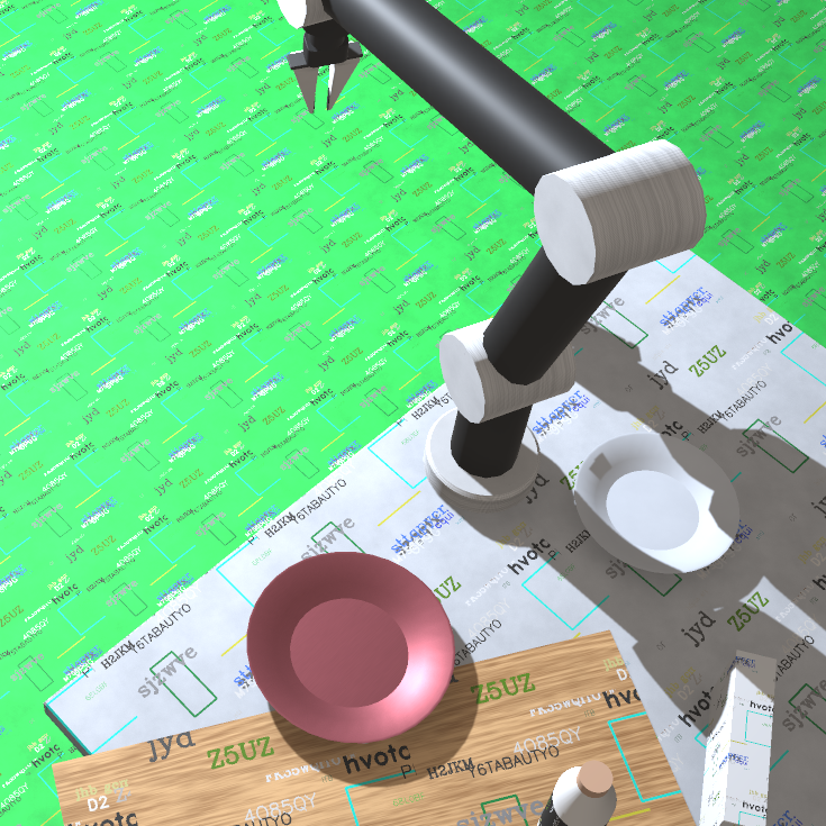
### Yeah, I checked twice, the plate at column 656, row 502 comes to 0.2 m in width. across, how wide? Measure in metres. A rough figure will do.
0.2 m.

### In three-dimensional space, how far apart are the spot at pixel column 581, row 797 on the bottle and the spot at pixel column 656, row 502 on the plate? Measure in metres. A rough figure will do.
Approx. 0.5 m.

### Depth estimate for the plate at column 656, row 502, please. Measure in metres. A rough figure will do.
Approx. 2 m.

